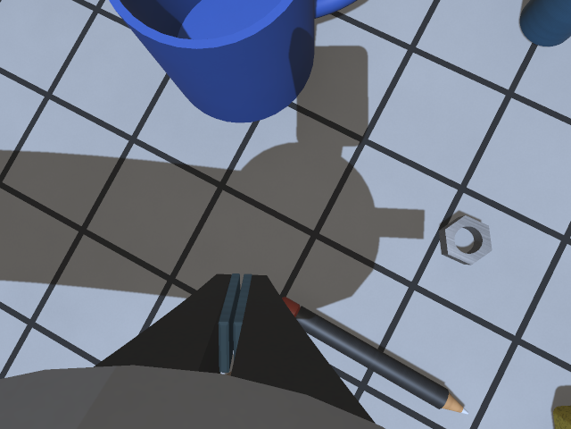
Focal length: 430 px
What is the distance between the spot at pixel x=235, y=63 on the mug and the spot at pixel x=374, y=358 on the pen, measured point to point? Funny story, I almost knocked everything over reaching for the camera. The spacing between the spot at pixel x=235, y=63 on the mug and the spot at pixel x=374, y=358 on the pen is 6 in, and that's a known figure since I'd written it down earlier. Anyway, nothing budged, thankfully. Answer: 6 in
